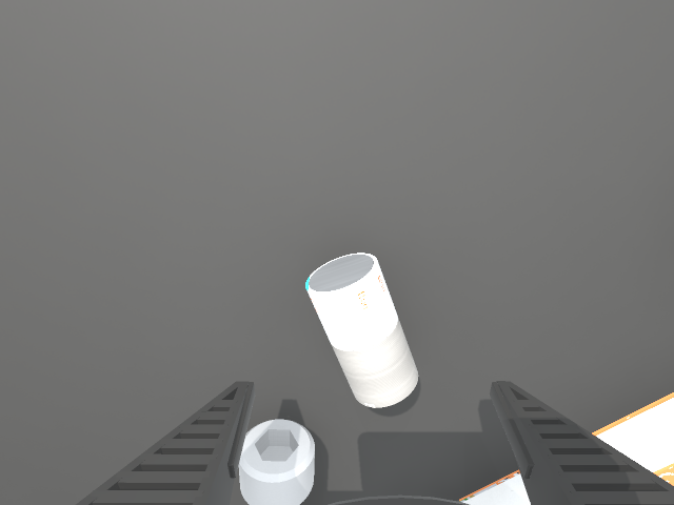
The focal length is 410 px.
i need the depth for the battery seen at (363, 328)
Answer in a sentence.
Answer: Seen from the camera, the battery seen at (363, 328) lies at a depth of 5.3 in.
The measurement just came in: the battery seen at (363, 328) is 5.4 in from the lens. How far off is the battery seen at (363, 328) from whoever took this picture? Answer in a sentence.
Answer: The battery seen at (363, 328) has a depth from the camera of 5.4 in.
